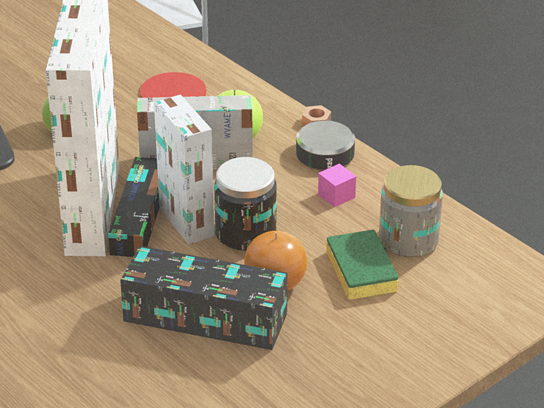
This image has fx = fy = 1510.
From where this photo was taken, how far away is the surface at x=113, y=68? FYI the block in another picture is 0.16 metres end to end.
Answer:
2.38 metres
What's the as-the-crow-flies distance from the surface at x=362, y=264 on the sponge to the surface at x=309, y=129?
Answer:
0.3 metres
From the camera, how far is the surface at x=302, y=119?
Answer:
2.25 metres
